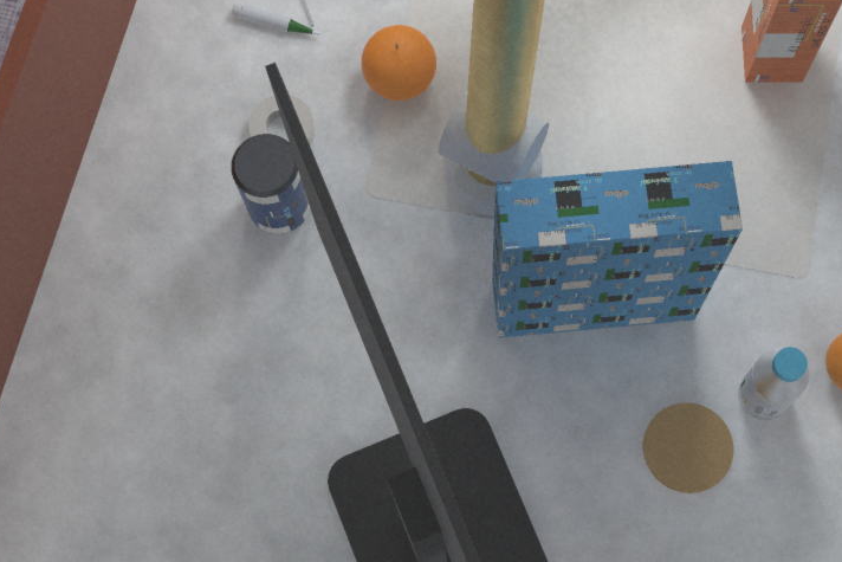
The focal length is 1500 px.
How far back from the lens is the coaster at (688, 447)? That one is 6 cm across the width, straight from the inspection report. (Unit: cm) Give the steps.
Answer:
True size: about 6.0 cm (as stated)
Edge pixels: (643, 447), (732, 447)
Size in the image = 732 - 643 = 89 px
Distance from the camera = focal length * true size / size in the image = 1500 * 6.0 / 89 = 101.1 cm
